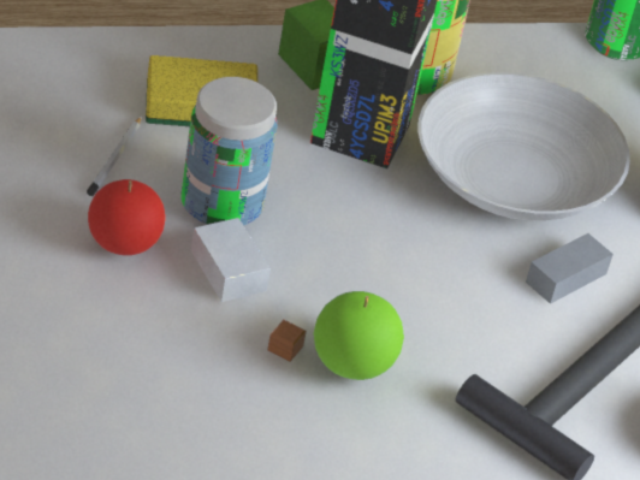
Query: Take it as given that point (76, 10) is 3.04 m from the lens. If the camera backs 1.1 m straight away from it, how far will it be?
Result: 4.14 m.
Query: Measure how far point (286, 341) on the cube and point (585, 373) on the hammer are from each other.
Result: 0.21 m.
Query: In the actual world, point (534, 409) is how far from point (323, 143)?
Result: 0.31 m.
